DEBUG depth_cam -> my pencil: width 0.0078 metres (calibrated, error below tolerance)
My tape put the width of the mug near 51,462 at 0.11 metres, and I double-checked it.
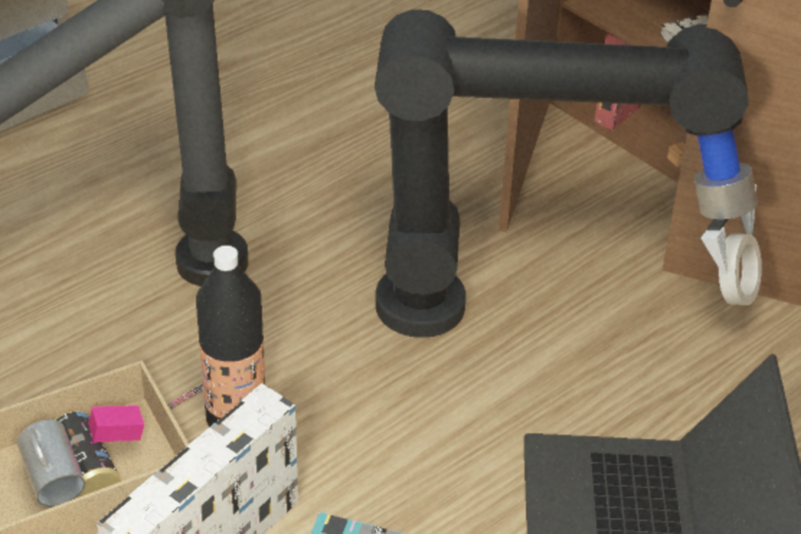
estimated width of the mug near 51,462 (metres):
0.11
